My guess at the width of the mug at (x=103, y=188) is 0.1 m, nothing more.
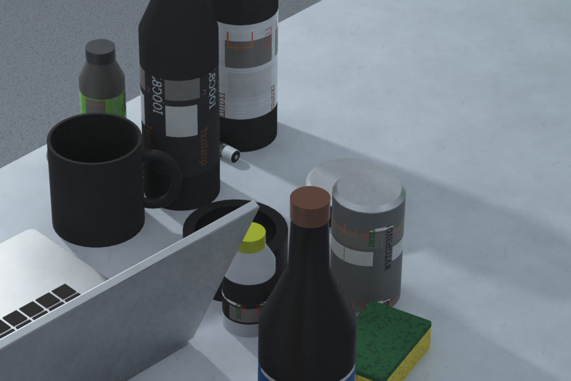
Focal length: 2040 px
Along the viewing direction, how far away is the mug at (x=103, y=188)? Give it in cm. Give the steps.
Actual size ~ 12.5 cm
Edges: (49, 183), (180, 174)
Apparent size = sqrt((180 - 49)**2 + (183 - 174)**2) = 131 px
Depth = focal length * actual size / apparent size = 2040 * 12.5 / 131 = 194.7 cm
